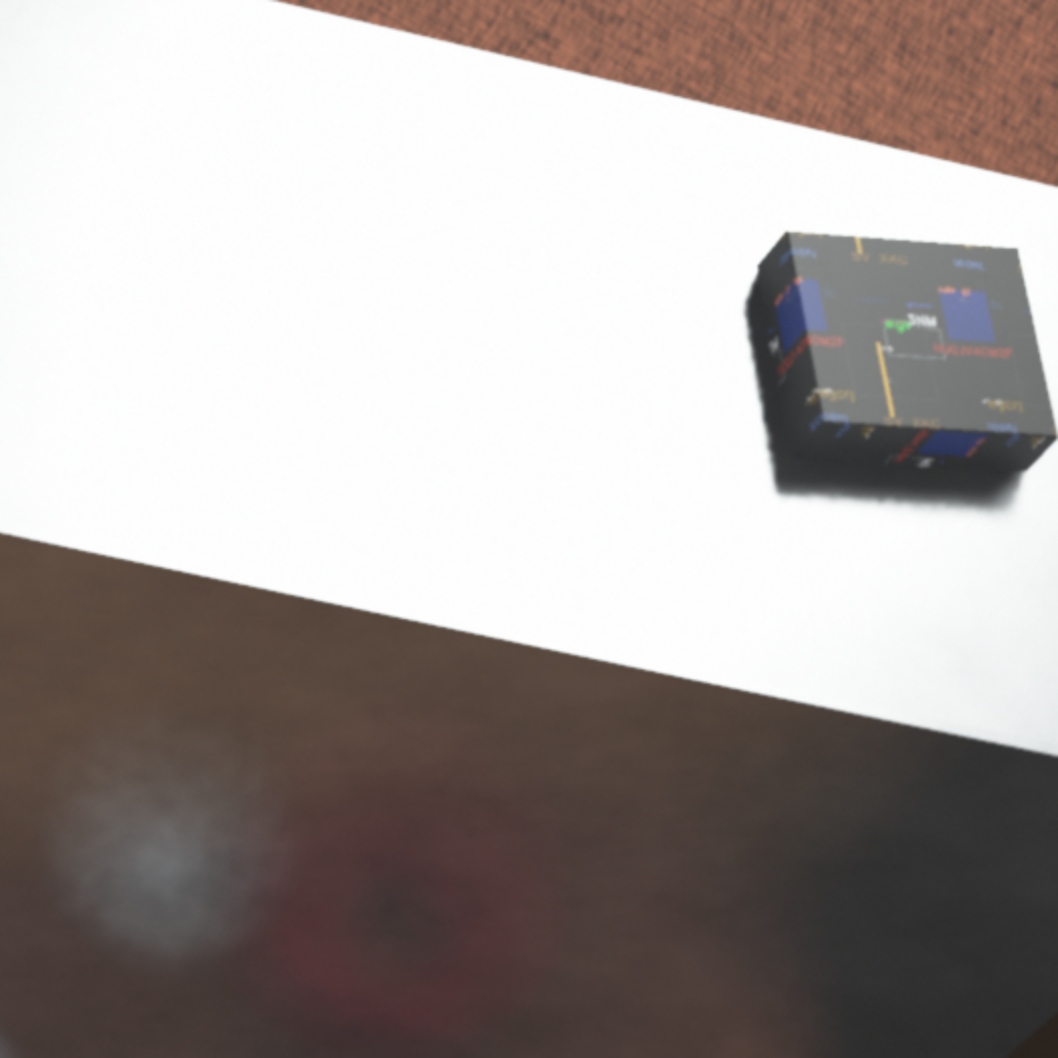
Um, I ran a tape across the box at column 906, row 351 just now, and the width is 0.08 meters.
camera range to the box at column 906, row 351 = 1.67 meters.
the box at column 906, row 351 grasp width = 0.08 meters.
